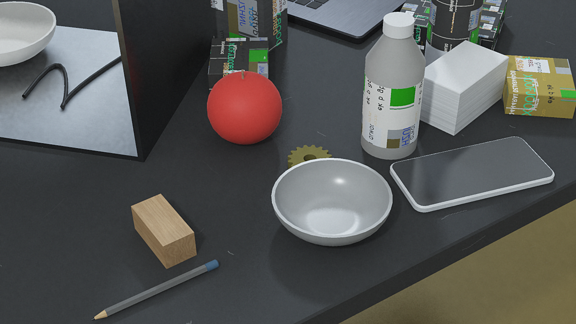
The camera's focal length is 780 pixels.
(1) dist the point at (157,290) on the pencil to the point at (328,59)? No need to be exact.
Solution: Estimated: 0.42 m.
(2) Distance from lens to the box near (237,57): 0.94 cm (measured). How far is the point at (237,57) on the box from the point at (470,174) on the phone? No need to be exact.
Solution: The distance is about 0.32 m.
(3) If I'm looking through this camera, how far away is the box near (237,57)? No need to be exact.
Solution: 0.94 cm can't be right. It looks like about 0.94 m.
